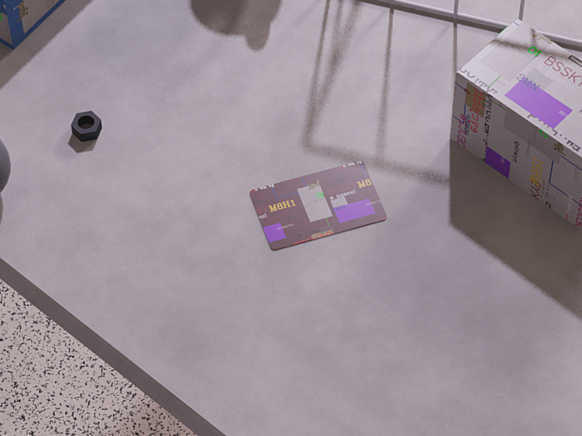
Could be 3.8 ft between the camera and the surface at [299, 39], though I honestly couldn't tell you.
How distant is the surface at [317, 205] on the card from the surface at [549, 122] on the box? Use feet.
0.6 ft
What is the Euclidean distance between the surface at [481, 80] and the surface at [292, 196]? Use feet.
0.5 ft
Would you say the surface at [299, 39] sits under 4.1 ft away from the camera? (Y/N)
N
